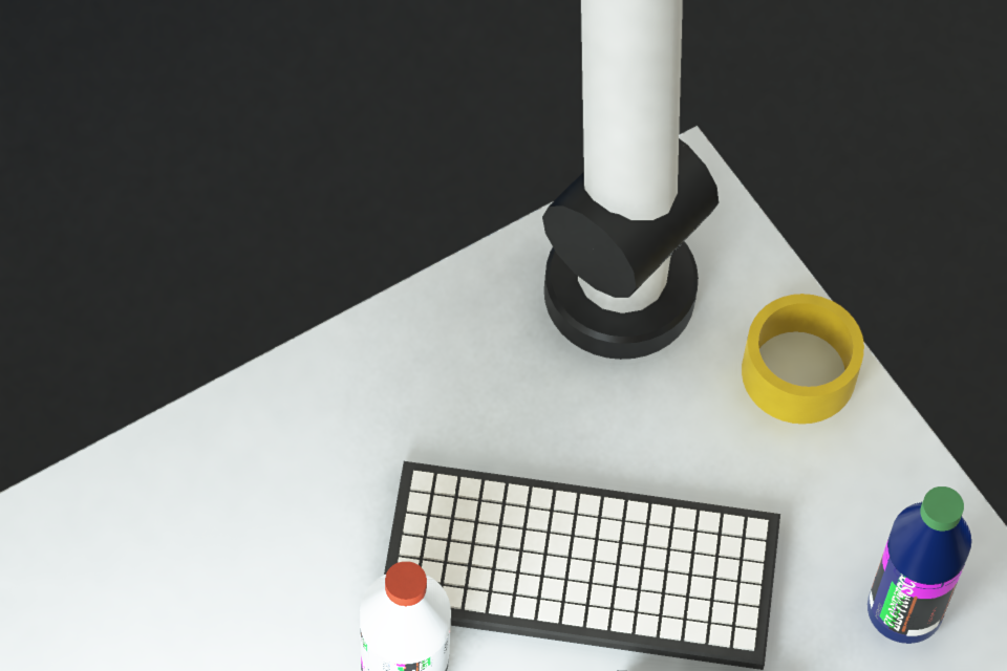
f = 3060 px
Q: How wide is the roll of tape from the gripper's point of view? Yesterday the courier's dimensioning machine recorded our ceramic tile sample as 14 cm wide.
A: 9 cm
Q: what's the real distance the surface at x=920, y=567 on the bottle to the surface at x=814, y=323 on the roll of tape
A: 30 cm
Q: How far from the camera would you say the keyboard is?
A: 238 cm
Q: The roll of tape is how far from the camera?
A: 249 cm
